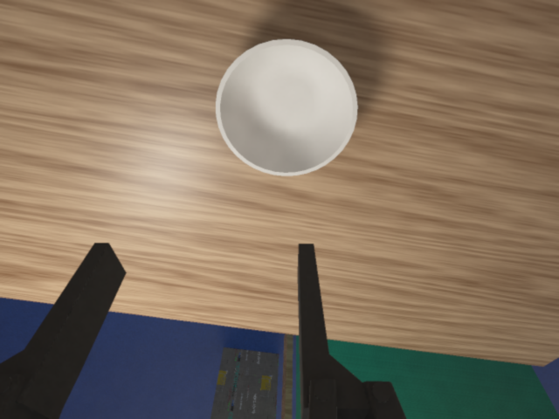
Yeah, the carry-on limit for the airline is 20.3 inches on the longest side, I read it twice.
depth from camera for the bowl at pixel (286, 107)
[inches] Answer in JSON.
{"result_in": 9.1}
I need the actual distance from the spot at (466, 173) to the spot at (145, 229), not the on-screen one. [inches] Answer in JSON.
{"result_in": 12.1}
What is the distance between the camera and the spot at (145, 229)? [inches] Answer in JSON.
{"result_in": 12.8}
